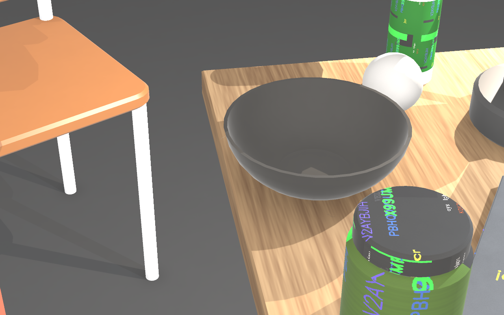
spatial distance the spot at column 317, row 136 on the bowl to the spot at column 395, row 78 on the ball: 0.09 m
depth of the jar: 0.441 m
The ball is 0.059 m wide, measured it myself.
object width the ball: 0.059 m
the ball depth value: 0.849 m
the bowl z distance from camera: 0.837 m
